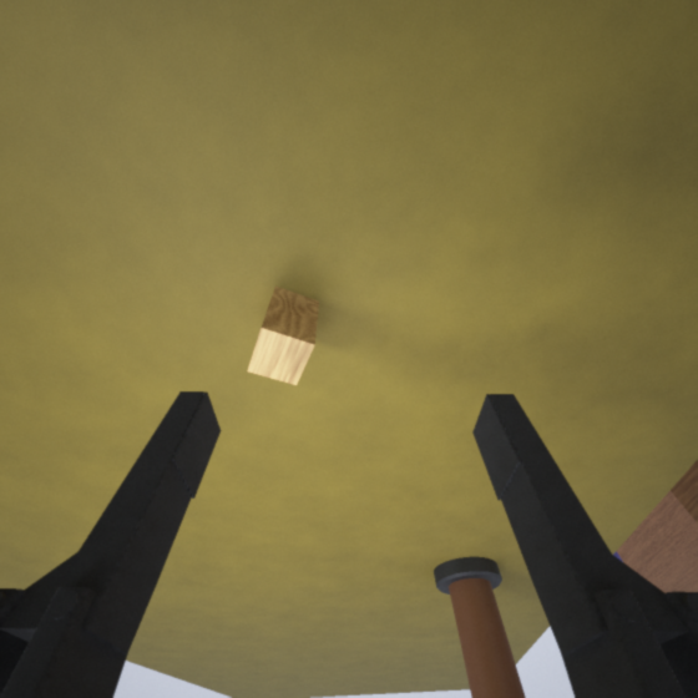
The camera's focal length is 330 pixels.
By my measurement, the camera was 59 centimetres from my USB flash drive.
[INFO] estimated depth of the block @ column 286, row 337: 16 centimetres
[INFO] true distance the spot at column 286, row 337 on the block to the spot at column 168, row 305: 9 centimetres
